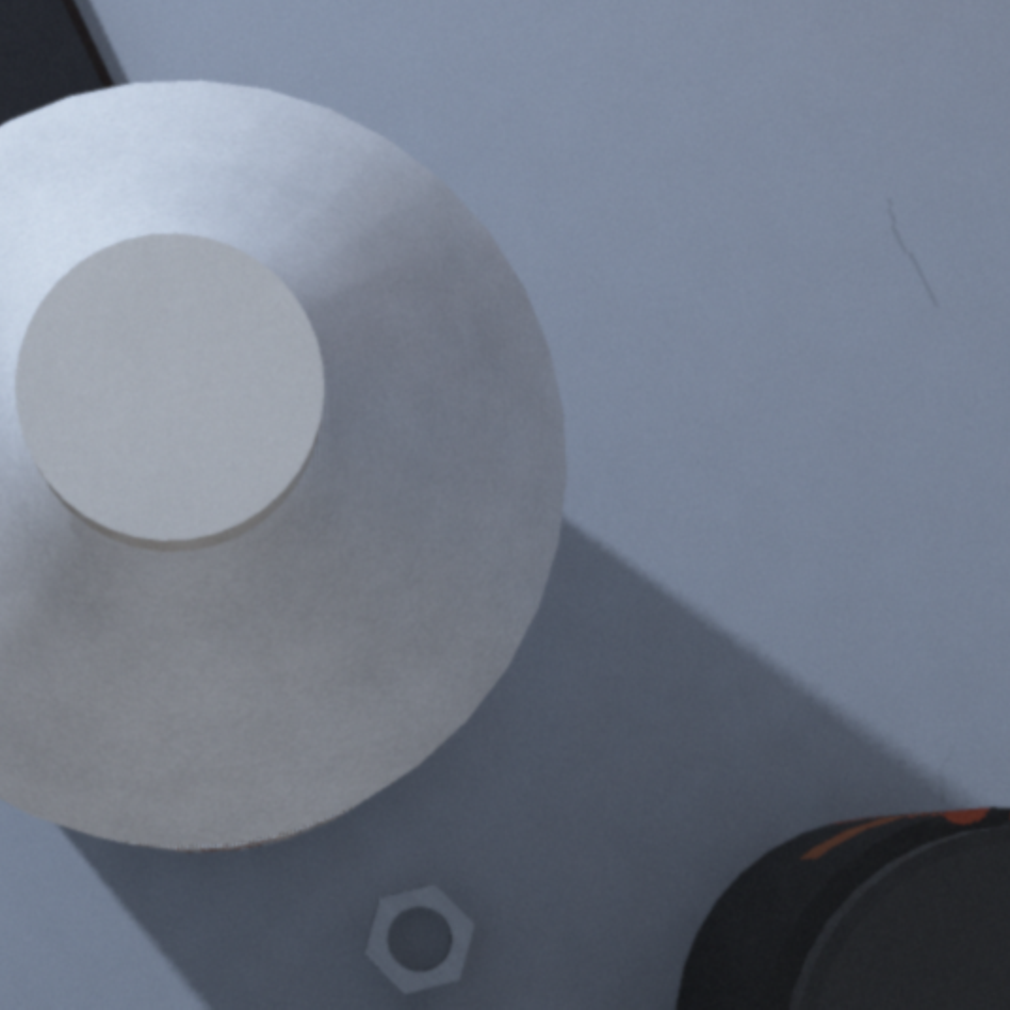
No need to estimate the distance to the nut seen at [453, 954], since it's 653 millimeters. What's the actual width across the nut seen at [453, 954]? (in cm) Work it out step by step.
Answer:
Depth = 65.3 cm (from the question)
Edges: (379, 898), (459, 978)
Apparent span = sqrt((459 - 379)^2 + (978 - 898)^2) = 113 px
Focal length ≈ 4460 px
True span = depth * apparent span / focal length = 65.3 * 113 / 4460 = 1.7 cm
